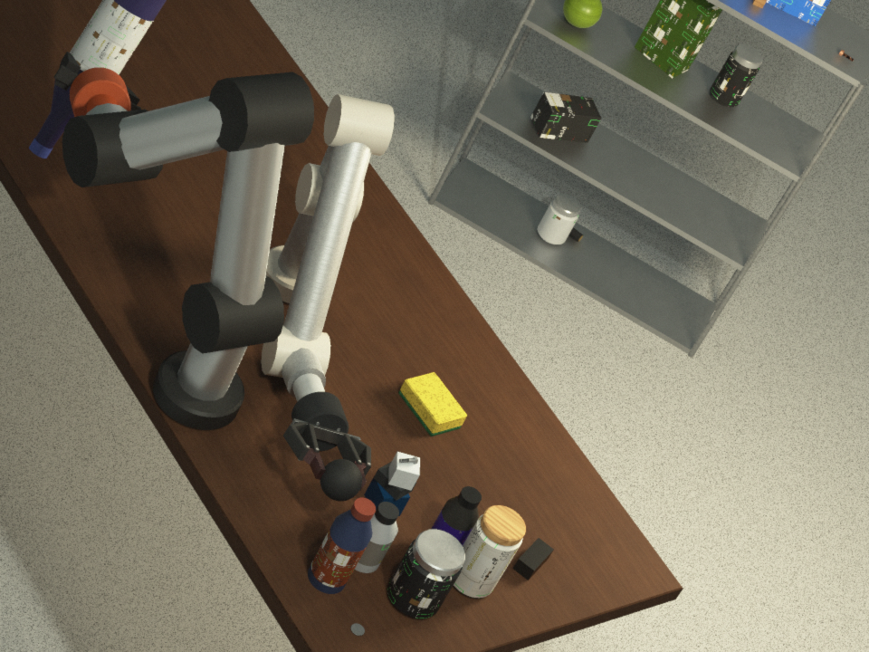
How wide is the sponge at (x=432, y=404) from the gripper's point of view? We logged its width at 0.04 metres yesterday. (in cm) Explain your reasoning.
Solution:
Actual size = 4.0 cm (as stated)
There's nothing to calculate: the width is 4.0 cm.
